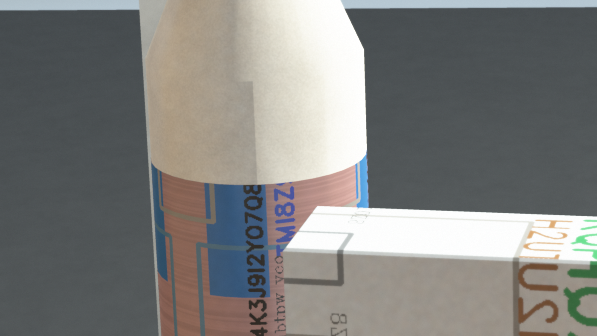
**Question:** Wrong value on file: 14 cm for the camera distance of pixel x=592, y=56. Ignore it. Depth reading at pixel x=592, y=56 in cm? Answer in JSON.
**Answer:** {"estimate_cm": 462}

